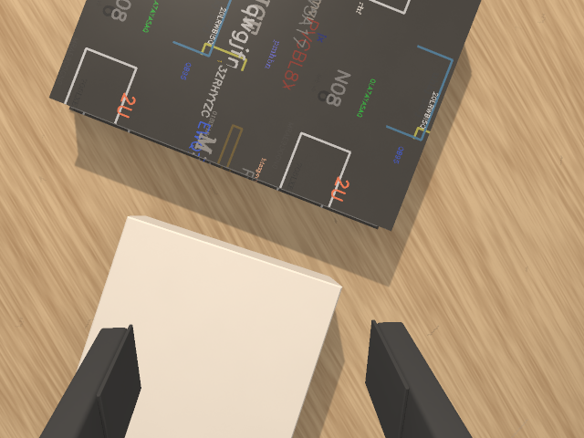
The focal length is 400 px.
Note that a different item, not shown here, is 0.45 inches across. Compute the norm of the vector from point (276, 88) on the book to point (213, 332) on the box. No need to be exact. 5 inches
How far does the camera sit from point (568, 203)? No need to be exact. 11 inches
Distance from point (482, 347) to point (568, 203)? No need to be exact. 4 inches
